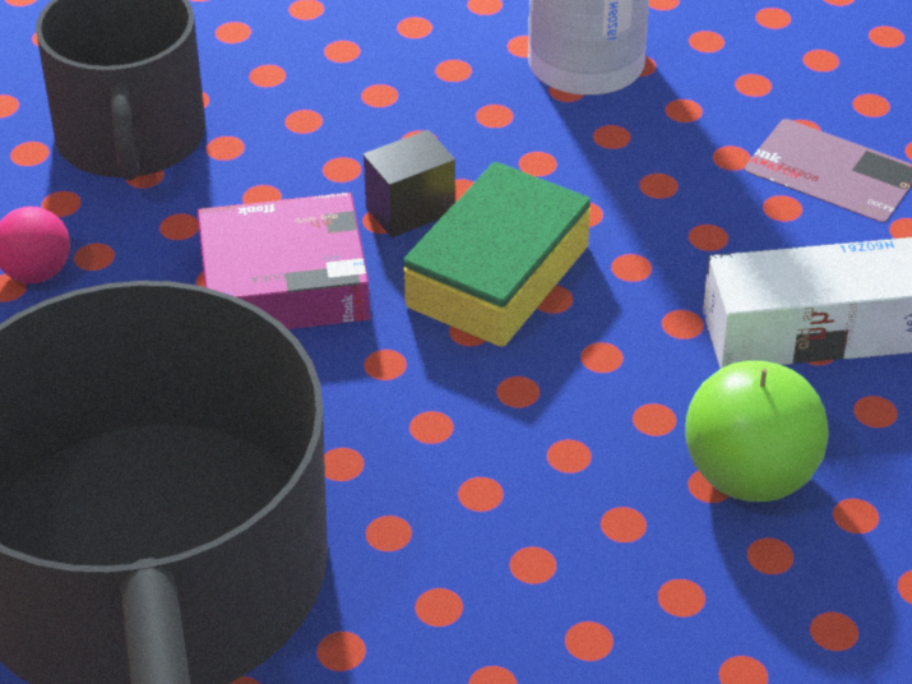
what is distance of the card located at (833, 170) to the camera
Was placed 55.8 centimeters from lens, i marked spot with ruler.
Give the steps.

Depth = 55.8 cm (given)
No estimate is needed, so the answer is 55.8 cm.
